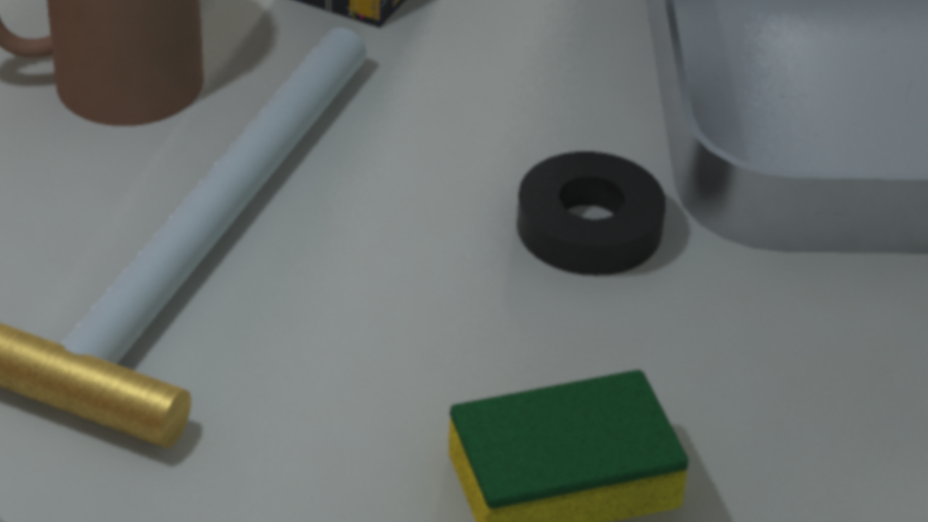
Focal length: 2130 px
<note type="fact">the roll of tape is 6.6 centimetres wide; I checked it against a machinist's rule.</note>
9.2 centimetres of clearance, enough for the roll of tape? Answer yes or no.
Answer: Yes
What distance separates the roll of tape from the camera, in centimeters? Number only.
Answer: 93.9
